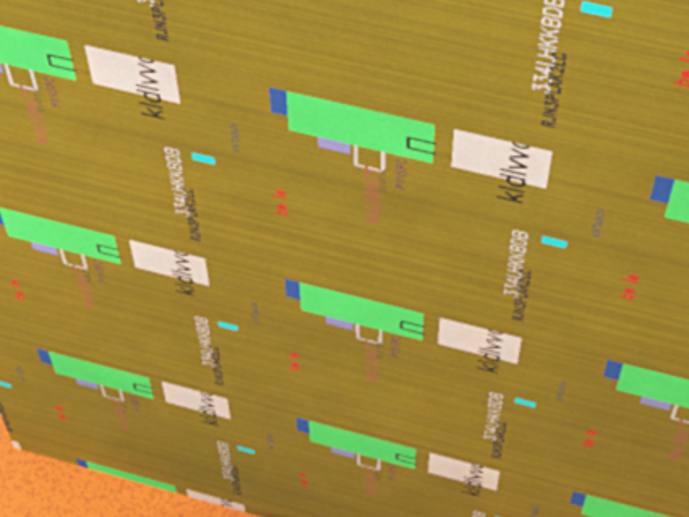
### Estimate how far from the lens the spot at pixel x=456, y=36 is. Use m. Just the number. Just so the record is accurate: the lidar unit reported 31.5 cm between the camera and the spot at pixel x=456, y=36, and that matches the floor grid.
0.315

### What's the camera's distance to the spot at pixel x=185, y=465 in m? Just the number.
0.539

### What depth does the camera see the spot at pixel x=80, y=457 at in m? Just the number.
0.561

